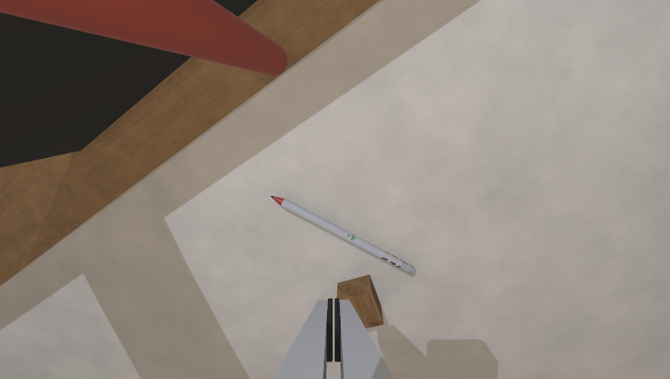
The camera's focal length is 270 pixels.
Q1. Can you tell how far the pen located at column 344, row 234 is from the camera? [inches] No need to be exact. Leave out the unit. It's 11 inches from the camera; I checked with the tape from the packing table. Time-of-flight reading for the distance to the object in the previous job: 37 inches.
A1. 11

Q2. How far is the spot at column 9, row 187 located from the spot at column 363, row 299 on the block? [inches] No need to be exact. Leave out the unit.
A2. 74

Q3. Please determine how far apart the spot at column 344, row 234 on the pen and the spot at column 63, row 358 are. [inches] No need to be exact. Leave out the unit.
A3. 17

